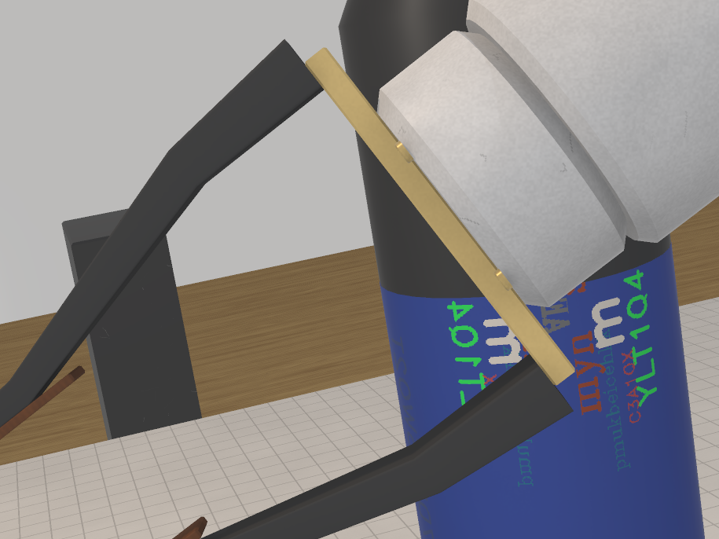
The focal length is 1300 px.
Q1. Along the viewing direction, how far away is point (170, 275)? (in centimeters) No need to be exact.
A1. 206 centimetres

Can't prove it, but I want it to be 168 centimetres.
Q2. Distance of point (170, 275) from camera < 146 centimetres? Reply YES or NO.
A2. NO

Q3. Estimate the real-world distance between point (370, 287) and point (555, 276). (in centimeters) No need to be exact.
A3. 396 centimetres

